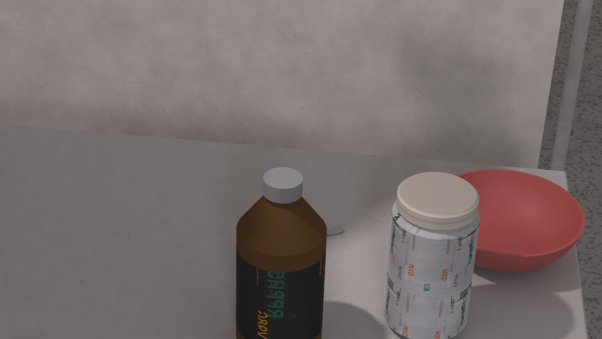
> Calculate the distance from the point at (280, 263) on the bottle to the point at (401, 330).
Around 13.7 centimetres.
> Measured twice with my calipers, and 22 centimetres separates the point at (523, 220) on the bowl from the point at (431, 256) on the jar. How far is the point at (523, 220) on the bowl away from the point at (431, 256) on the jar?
22 centimetres.
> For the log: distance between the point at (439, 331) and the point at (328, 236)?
Around 17.3 centimetres.
